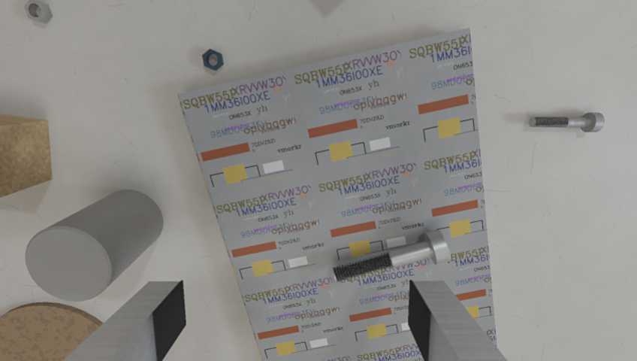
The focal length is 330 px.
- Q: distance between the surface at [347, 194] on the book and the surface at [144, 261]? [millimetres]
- around 139 mm
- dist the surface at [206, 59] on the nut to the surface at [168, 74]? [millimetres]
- around 24 mm
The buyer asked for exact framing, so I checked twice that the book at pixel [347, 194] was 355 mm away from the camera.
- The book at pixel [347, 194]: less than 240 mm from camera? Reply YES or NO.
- NO
